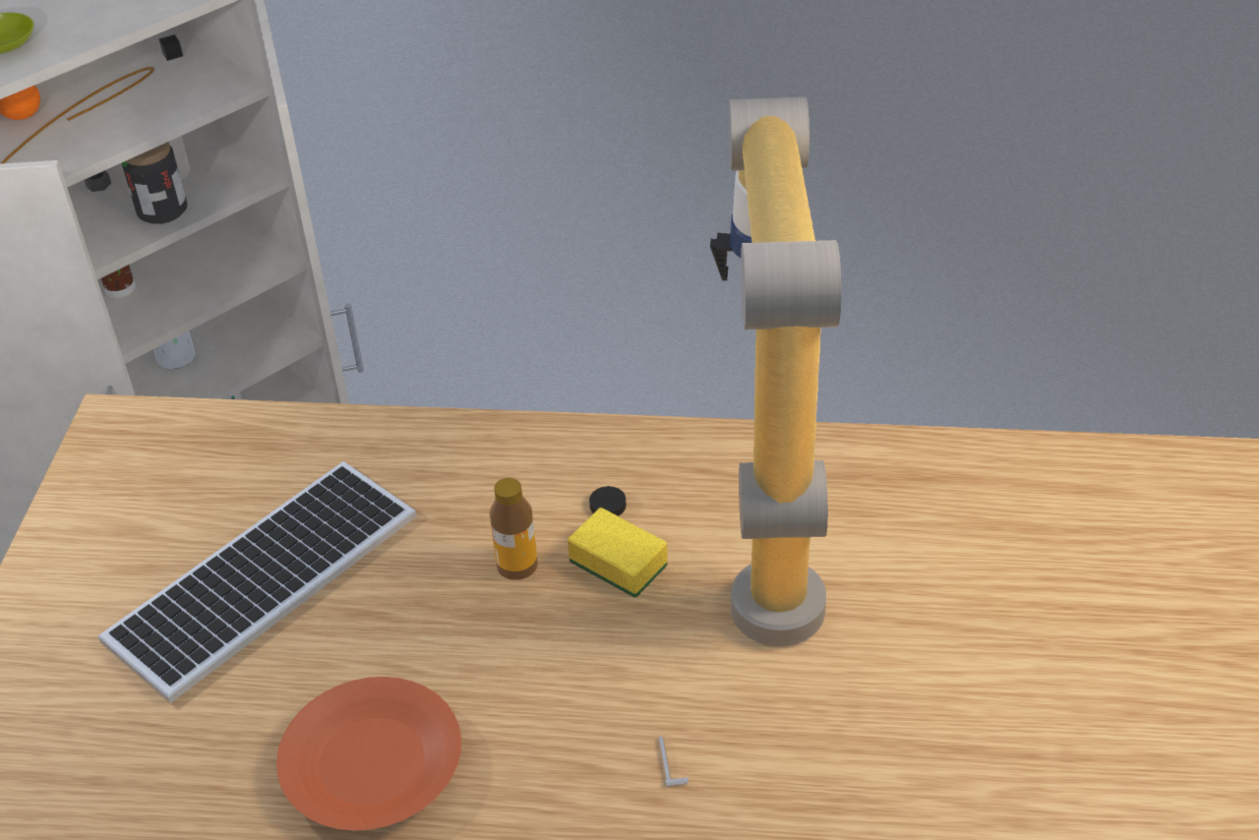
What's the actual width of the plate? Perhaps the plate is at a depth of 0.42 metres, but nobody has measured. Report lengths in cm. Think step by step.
Distance ≈ 167.3 cm
Edge pixels: (279, 783), (458, 723)
Size in pixels = √((458 - 279)² + (783 - 723)²) = 189 px
Focal length ≈ 1640 px
Actual size = distance · size in pixels / focal length = 167.3 · 189 / 1640 = 19.3 cm
